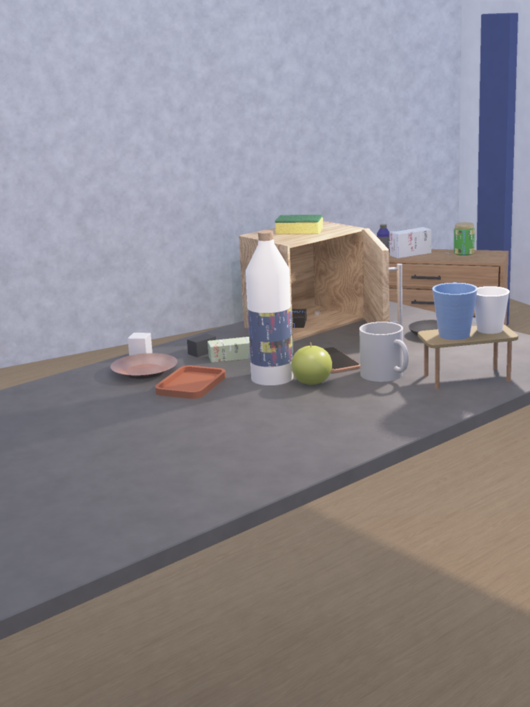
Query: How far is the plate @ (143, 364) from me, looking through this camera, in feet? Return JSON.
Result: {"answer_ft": 7.4}
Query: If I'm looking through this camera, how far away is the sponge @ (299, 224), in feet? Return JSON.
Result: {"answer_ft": 7.9}
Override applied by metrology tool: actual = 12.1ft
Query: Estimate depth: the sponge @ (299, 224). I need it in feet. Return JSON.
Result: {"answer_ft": 12.1}
